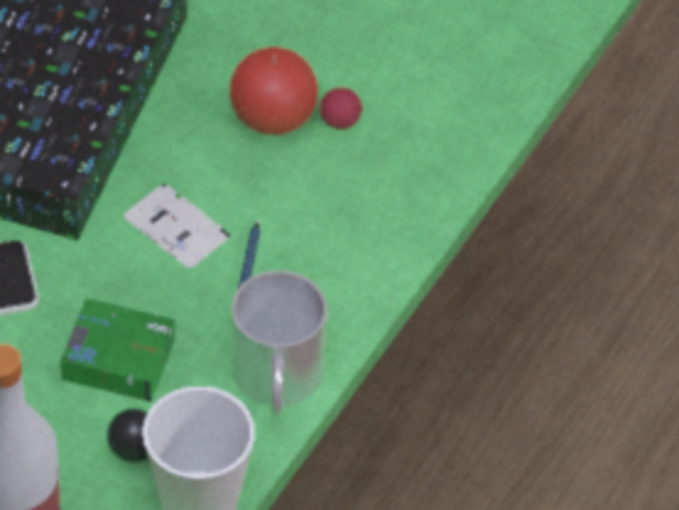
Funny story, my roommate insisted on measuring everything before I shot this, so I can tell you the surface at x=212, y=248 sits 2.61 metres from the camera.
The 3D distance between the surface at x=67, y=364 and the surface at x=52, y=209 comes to 0.15 metres.
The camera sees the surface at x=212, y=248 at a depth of 2.61 metres.
